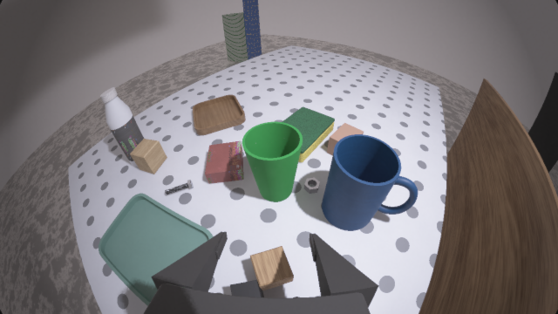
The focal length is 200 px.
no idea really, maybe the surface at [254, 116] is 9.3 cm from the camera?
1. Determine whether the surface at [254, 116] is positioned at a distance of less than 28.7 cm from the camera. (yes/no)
No.
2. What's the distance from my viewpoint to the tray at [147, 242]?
20.6 cm.
